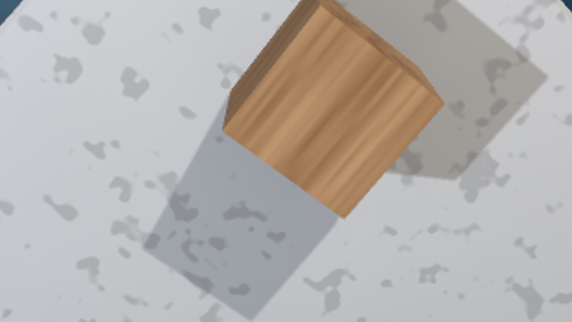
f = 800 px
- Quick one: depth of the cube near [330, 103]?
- Maybe 20.8 cm.
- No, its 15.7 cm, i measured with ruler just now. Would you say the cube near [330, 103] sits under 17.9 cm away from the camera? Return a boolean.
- true
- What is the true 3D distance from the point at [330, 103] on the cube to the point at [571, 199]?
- I get 7.7 cm.
